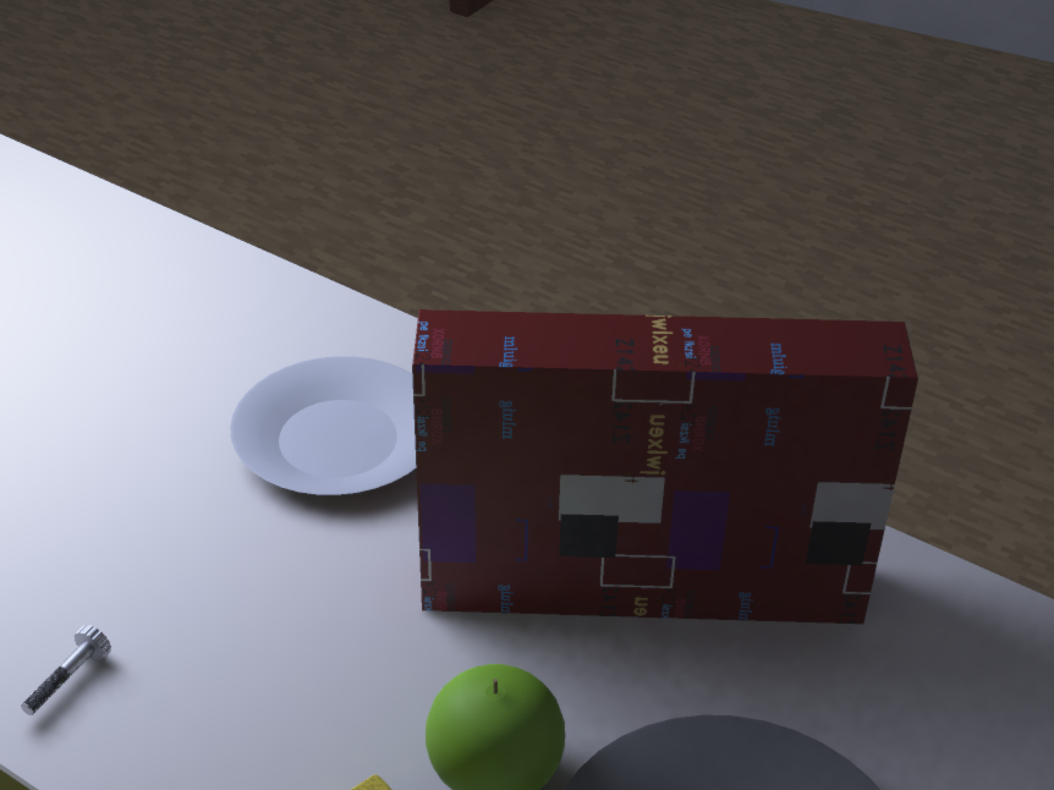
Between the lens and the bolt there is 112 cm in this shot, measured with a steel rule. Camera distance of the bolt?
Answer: 112 cm
